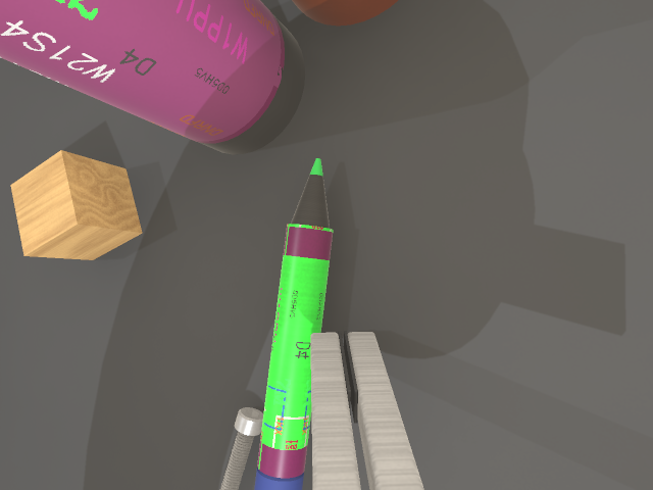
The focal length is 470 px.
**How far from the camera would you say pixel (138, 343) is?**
18.6 cm

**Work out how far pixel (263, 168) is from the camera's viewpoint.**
16.8 cm

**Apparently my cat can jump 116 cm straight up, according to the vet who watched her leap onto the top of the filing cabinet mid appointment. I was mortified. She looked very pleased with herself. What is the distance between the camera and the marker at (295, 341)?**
14.1 cm

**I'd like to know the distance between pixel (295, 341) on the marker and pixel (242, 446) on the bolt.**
4.4 cm

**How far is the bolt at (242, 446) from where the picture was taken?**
15.4 cm

